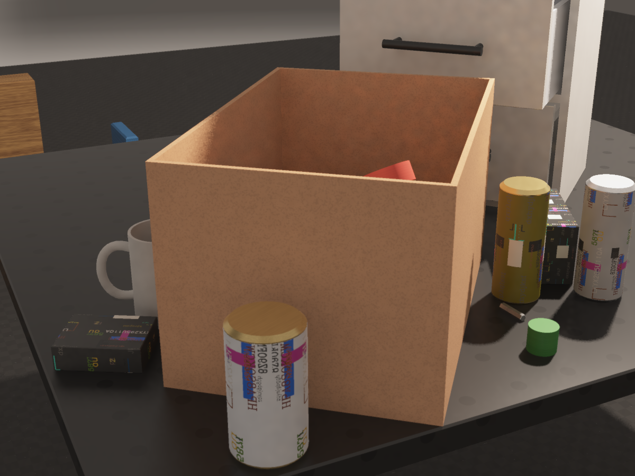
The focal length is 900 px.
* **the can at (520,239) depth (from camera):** 0.958 metres
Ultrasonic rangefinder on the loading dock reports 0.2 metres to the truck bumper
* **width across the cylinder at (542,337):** 0.029 metres
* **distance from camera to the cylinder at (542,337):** 0.882 metres
